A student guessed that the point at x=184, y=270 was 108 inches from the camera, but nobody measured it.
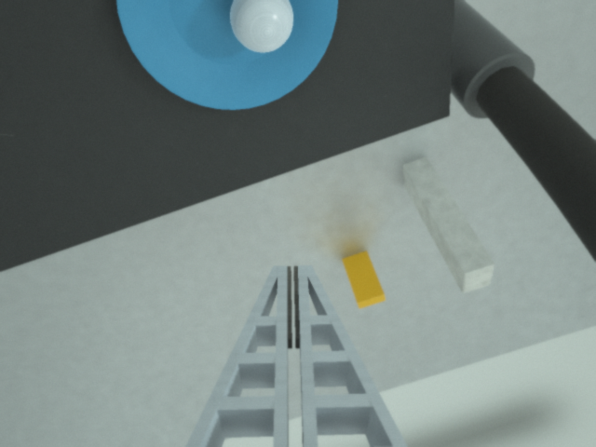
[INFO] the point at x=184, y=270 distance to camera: 82 inches
